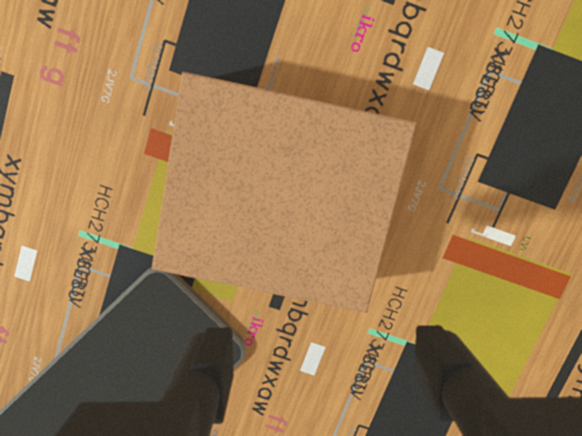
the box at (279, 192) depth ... 20.7 centimeters.
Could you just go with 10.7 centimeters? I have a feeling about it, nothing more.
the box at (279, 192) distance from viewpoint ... 20.7 centimeters.
